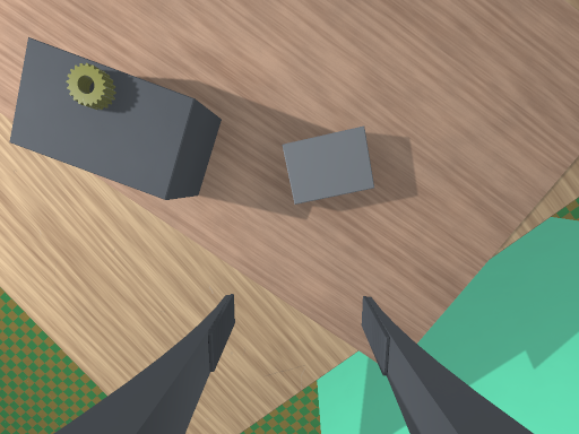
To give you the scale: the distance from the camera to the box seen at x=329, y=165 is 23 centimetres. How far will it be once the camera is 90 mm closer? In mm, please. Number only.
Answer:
140
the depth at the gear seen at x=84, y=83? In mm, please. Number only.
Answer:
187
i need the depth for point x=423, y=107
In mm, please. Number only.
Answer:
244
